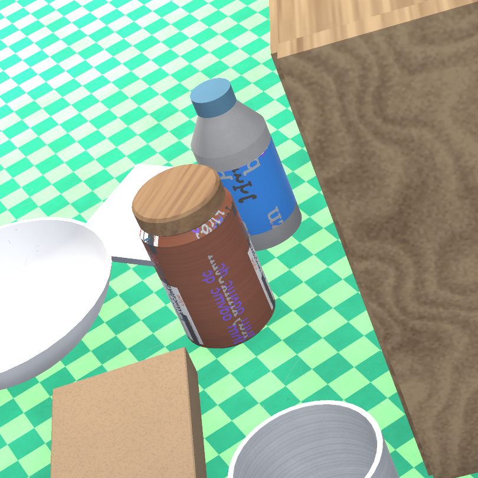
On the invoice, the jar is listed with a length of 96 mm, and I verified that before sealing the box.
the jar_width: 49 mm
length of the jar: 96 mm
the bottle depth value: 830 mm
